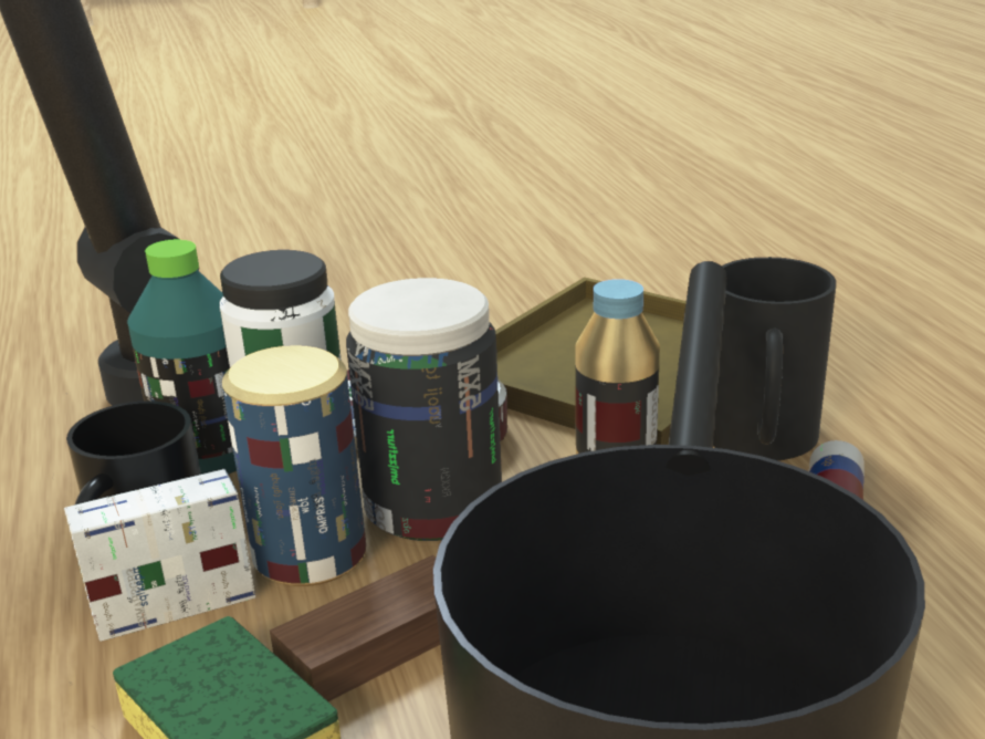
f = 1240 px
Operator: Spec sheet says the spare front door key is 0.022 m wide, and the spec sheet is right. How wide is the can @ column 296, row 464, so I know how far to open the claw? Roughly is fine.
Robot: 0.06 m
